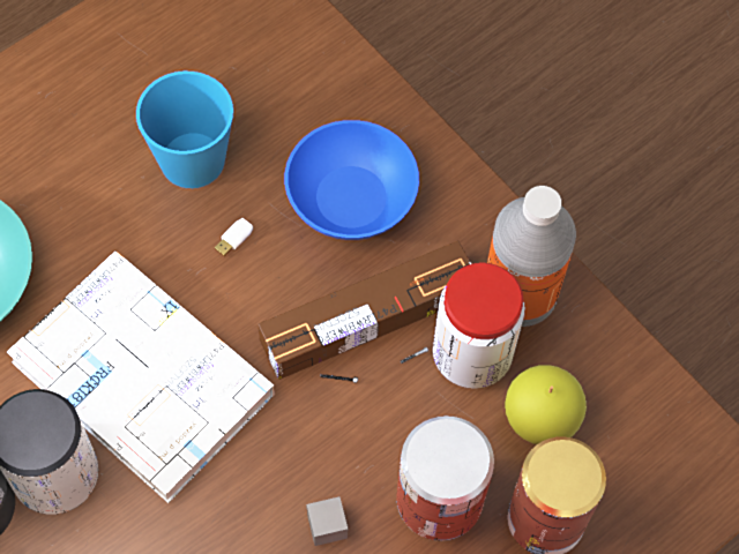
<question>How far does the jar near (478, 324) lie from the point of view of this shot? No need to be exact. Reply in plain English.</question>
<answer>The depth is 1.3m.</answer>
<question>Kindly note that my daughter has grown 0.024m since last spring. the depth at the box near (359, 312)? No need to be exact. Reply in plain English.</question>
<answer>It's 1.4m away.</answer>
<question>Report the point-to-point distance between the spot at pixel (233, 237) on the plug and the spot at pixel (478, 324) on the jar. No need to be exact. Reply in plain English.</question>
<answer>About 0.3m, straight-line.</answer>
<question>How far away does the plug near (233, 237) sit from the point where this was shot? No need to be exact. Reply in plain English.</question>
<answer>That's 1.4m.</answer>
